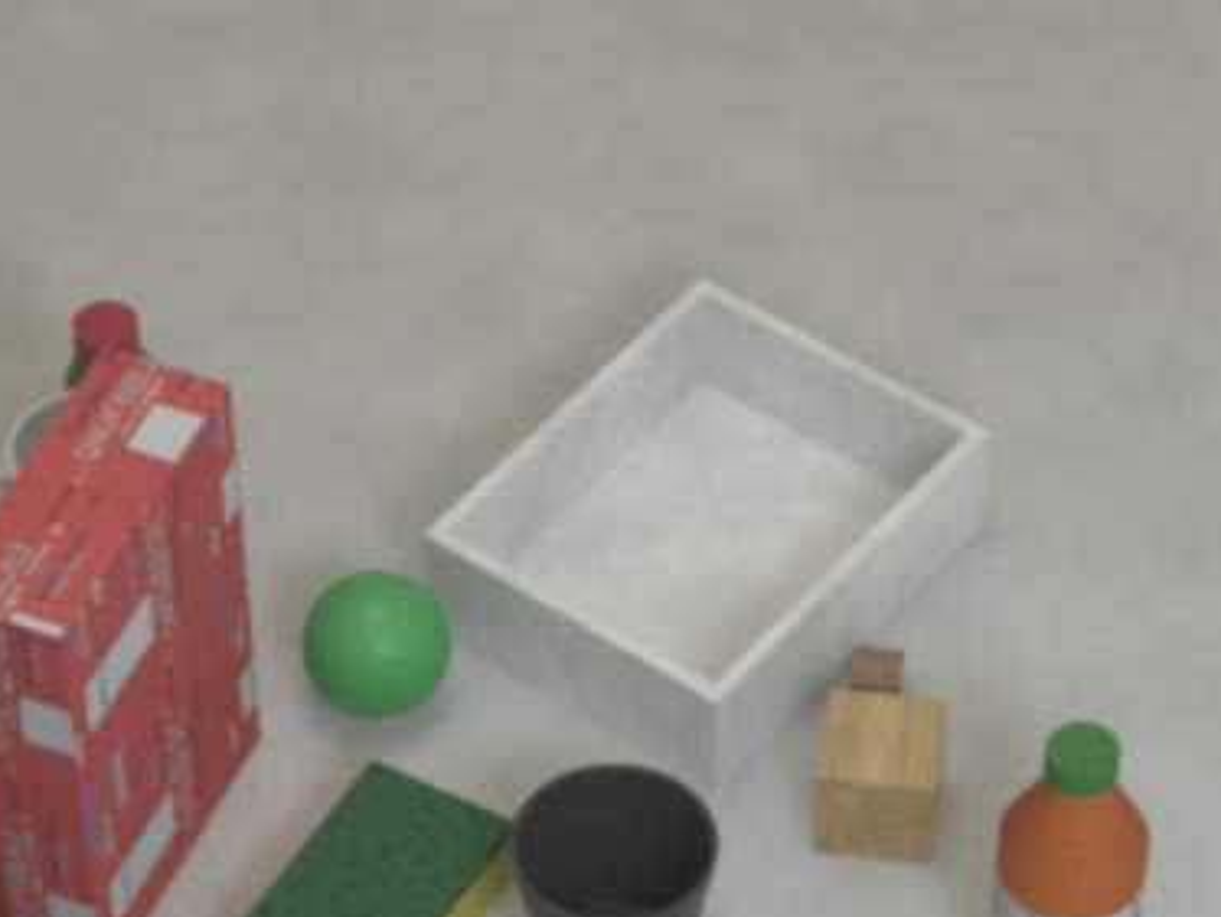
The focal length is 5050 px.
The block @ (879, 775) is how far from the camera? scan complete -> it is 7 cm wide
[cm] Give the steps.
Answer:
Real size ≈ 7.0 cm (from the question)
Endpoints: (817, 769), (937, 782)
Apparent size = √((937 − 817)² + (782 − 769)²) = 121 px
Distance from the camera = focal length × real size ÷ apparent size = 5050 × 7.0 ÷ 121 = 292.1 cm
